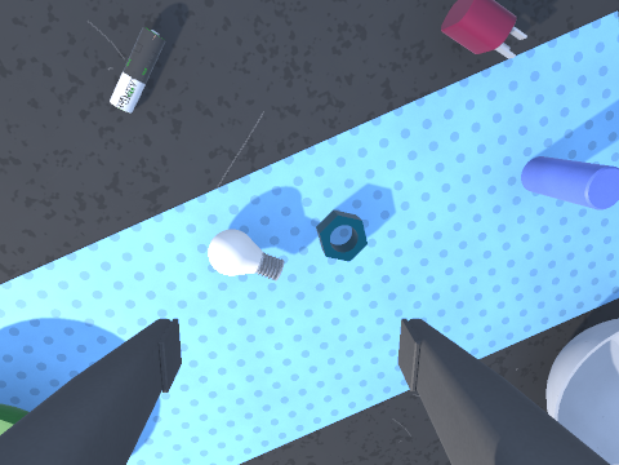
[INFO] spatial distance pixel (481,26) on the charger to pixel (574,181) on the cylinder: 11.4 cm.
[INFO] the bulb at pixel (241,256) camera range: 25.6 cm.
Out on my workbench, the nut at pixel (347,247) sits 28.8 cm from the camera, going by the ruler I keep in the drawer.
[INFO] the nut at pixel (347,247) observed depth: 28.8 cm.
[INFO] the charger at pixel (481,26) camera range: 23.4 cm.
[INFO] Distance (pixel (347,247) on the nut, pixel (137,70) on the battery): 18.1 cm.
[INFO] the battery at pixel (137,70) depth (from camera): 23.2 cm.
